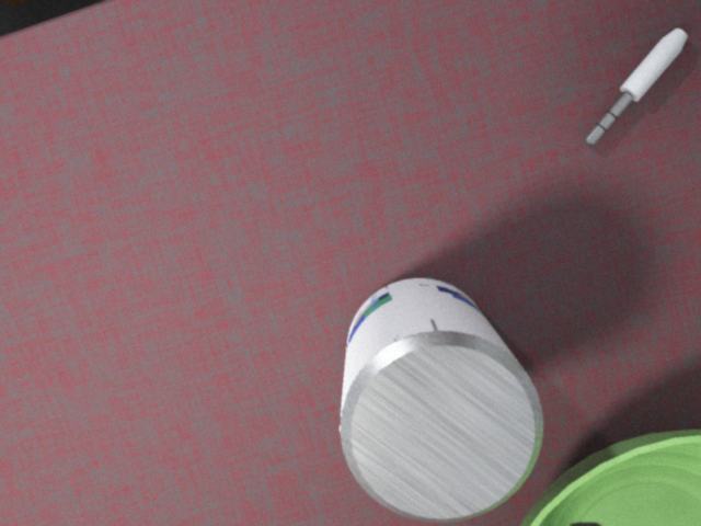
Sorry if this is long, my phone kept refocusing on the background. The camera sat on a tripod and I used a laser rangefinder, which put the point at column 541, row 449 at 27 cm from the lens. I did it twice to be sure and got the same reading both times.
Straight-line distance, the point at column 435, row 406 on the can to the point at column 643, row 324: 12.5 cm.
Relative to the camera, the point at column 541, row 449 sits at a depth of 27 cm.
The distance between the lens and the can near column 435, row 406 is 17.9 cm.
